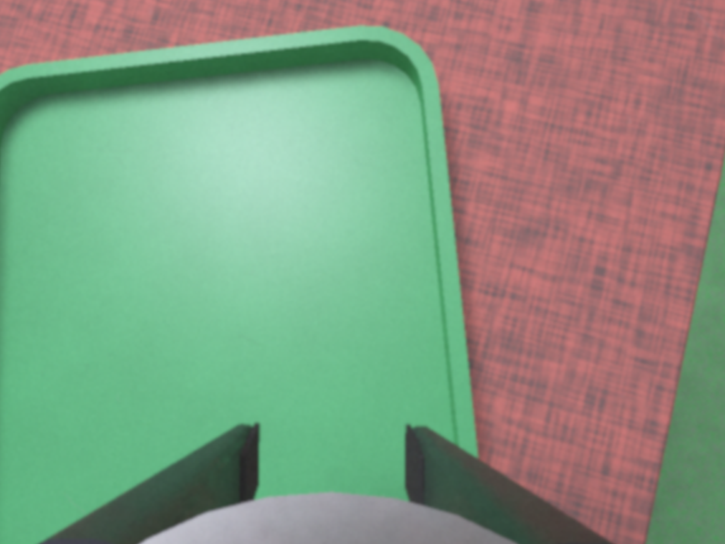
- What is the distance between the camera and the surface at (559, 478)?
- 219 mm
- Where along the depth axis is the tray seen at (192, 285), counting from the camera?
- 232 mm
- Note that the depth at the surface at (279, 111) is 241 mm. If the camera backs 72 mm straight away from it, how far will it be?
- 313 mm
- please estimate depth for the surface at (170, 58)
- 229 mm
